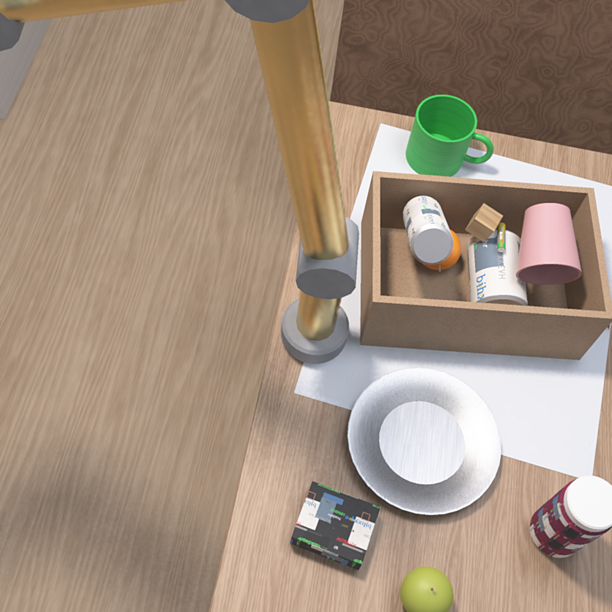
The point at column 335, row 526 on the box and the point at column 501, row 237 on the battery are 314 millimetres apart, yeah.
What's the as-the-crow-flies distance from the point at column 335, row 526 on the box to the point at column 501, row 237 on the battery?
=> 314 millimetres
